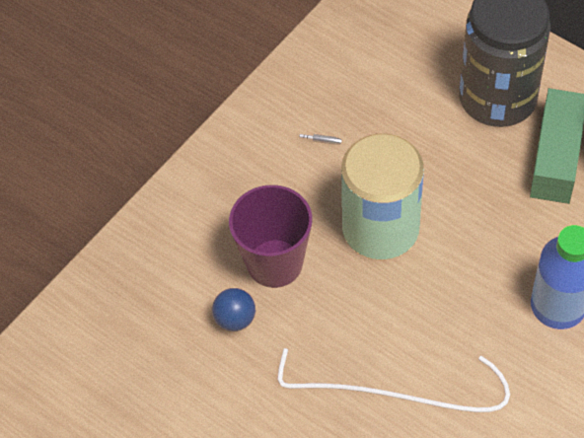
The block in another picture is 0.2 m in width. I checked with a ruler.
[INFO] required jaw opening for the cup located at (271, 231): 0.07 m
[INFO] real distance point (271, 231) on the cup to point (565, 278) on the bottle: 0.29 m
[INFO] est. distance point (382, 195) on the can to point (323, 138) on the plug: 0.18 m
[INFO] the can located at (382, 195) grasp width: 0.07 m
